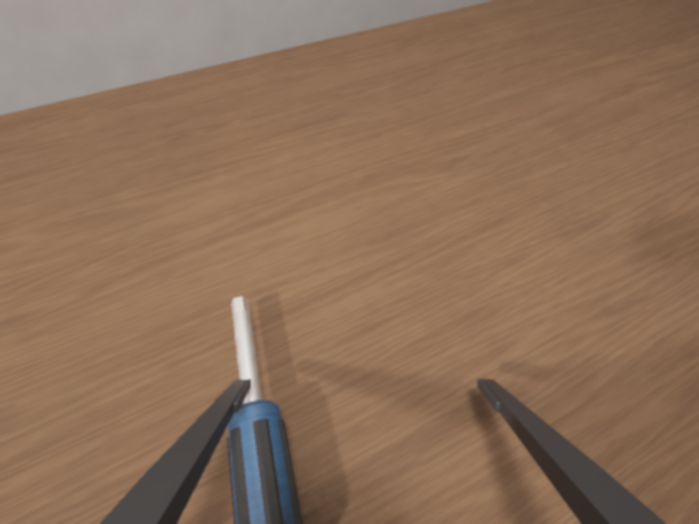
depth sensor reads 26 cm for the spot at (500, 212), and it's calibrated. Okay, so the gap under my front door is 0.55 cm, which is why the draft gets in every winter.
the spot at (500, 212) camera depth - 26 cm
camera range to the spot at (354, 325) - 21 cm
